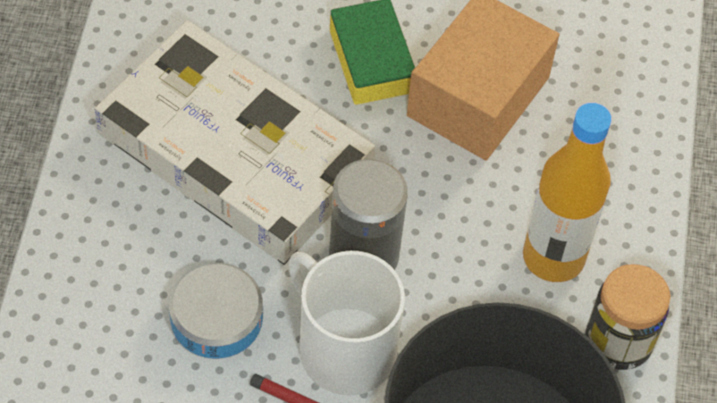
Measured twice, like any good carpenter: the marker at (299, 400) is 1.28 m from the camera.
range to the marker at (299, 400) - 1.28 m
